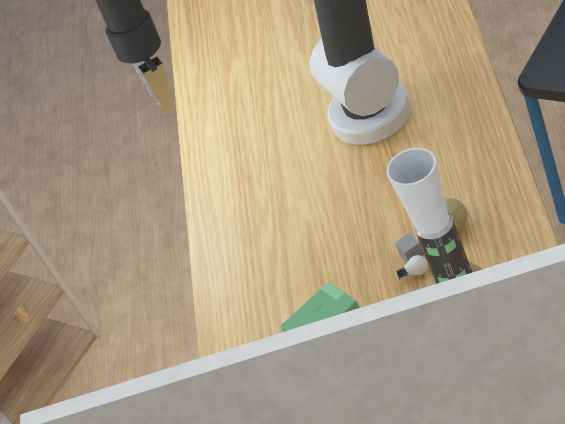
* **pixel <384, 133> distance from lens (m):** 2.3
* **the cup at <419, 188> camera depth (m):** 1.7
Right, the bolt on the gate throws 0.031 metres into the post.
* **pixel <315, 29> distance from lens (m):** 2.6
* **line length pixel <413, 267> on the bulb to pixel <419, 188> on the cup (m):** 0.4
